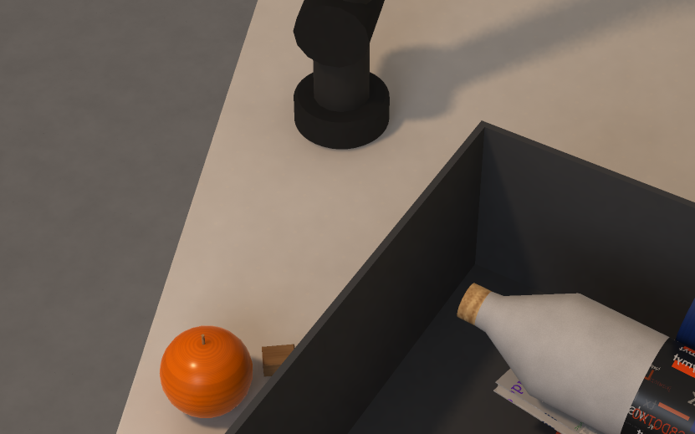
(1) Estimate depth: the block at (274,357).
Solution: Approximately 1390 mm.
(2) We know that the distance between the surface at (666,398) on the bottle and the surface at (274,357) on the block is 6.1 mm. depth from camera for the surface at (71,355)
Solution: Approximately 2583 mm.
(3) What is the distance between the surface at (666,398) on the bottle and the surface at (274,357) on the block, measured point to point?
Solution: It looks closer to 356 mm, so I'd double-check that 6.1 mm.
